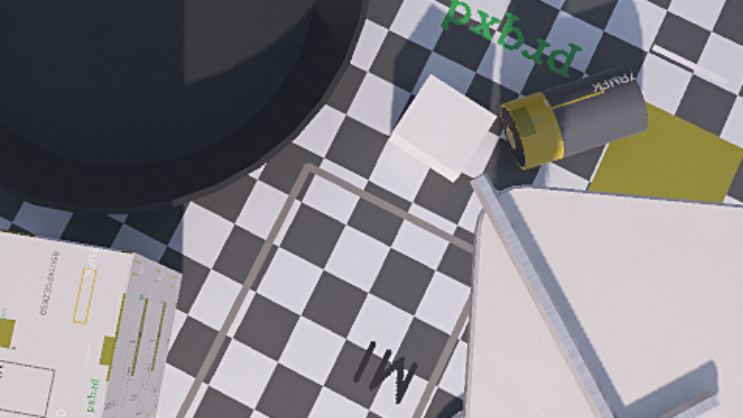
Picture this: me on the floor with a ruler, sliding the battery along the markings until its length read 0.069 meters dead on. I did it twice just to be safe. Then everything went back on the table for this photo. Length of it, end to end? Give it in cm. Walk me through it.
Actual size = 6.9 cm (as stated)
Answer: 6.9 cm
